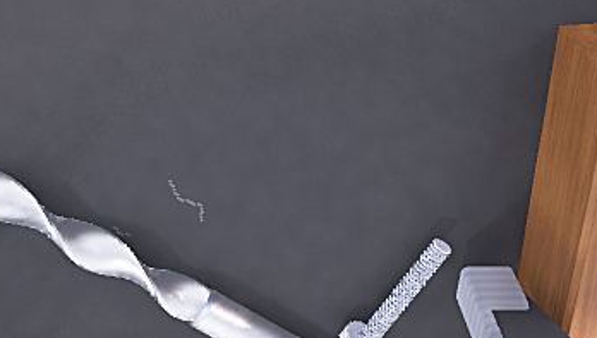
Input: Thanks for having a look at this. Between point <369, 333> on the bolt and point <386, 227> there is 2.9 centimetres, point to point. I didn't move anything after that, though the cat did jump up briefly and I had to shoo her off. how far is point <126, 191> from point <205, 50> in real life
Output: ~4 centimetres
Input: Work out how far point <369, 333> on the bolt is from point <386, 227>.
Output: 2.9 centimetres
